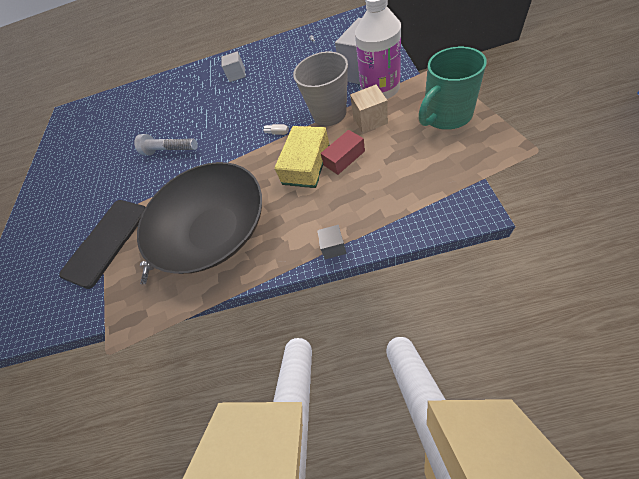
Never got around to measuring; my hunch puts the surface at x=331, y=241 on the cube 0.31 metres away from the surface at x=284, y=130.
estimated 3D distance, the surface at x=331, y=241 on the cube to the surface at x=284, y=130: 0.256 metres.
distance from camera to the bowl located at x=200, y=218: 0.494 metres.
